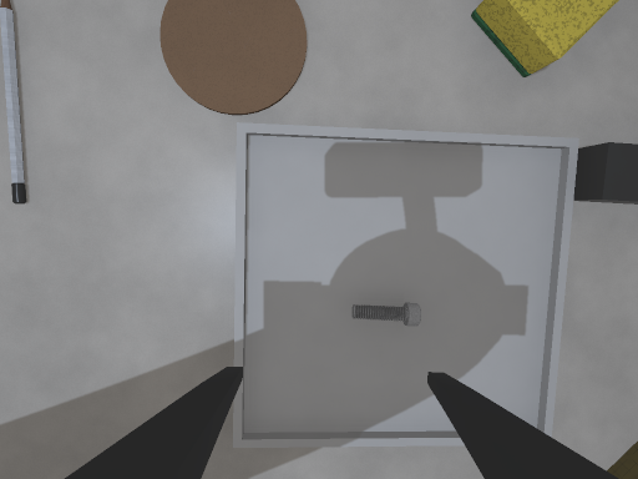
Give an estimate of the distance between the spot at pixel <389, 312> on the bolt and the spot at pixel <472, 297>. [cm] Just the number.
6.4

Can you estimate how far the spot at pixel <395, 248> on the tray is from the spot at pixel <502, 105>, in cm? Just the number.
12.3

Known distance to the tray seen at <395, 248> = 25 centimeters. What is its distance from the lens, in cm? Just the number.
25

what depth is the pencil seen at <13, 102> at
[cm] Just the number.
22.4

